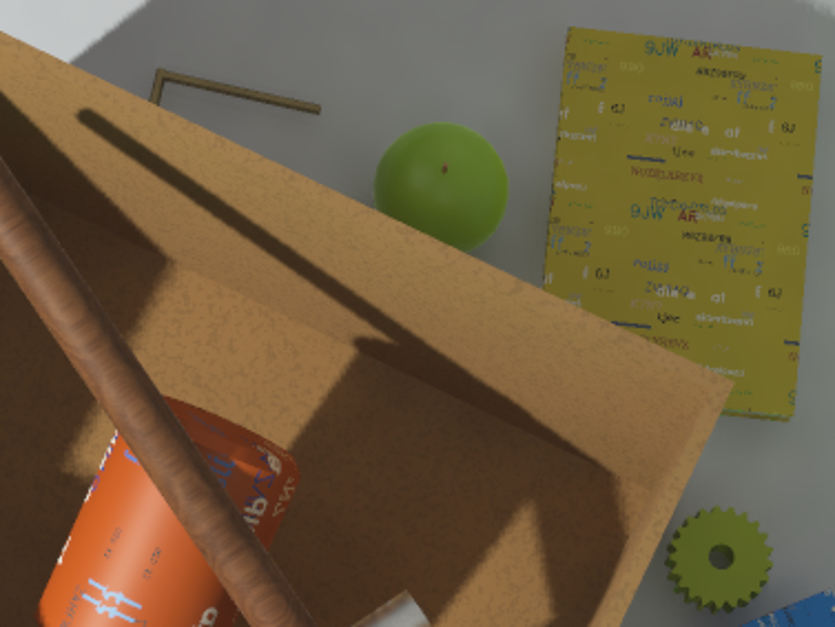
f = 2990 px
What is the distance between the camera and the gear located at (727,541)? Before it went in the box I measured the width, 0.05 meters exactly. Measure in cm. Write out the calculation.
Physical span ≈ 5.0 cm (from the question)
Edge pixels: (681, 528), (757, 592)
Span in pixels = √((757 - 681)² + (592 - 528)²) = 99 px
Depth = focal length · physical span / span in pixels = 2990 · 5.0 / 99 = 151.0 cm
